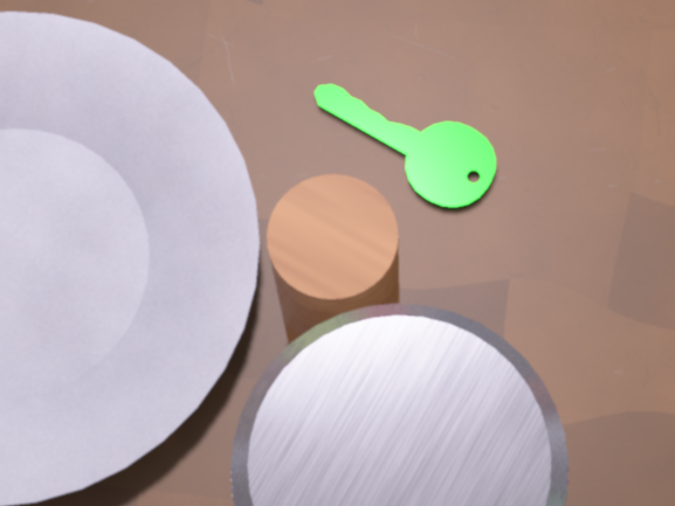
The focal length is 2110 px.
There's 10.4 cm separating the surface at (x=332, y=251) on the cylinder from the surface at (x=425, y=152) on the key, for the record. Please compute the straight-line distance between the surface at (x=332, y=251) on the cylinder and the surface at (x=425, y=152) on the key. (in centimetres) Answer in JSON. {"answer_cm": 10.4}
